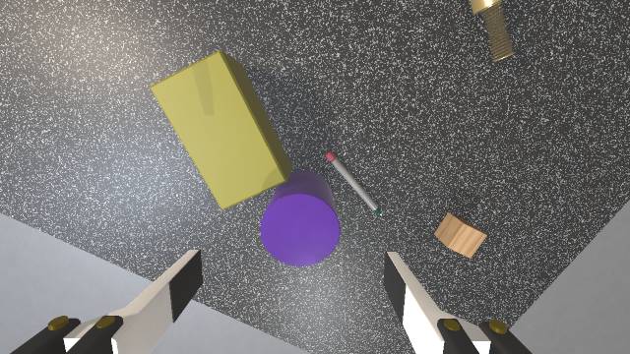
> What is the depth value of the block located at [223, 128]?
18.7 cm
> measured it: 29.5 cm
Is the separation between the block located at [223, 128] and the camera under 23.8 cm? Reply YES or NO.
NO
